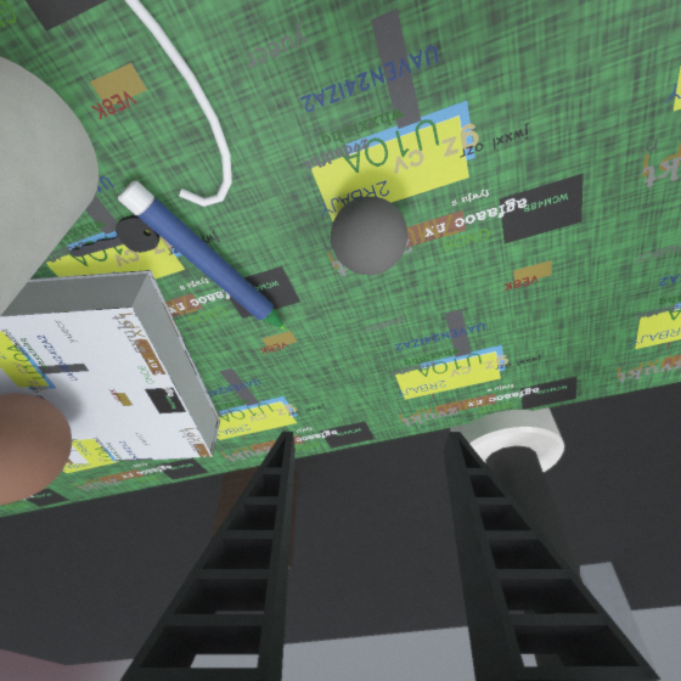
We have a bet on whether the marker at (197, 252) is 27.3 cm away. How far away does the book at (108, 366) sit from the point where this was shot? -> 27.9 cm
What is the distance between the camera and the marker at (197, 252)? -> 24.7 cm
